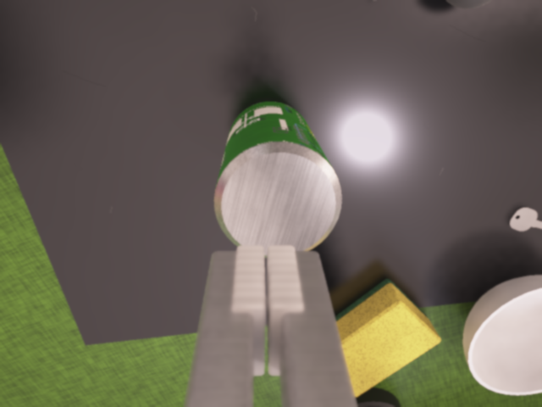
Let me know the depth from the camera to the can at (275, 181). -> 0.185 m
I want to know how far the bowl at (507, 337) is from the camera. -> 0.394 m
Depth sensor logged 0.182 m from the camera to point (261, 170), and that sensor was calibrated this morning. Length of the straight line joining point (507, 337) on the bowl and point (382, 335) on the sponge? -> 0.154 m
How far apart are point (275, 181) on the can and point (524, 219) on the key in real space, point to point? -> 0.272 m
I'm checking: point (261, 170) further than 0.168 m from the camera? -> Yes
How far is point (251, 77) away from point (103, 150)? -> 0.13 m
